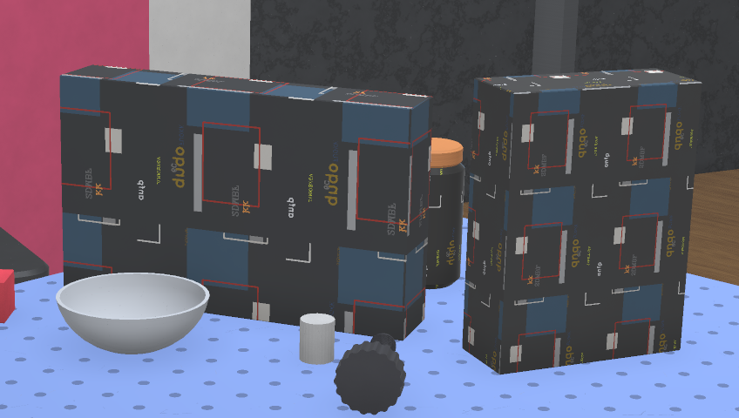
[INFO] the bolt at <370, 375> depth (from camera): 114 centimeters.
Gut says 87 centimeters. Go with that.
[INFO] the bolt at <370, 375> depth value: 114 centimeters.
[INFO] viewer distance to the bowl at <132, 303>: 132 centimeters.
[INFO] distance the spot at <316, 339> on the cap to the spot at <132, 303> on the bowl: 17 centimeters.
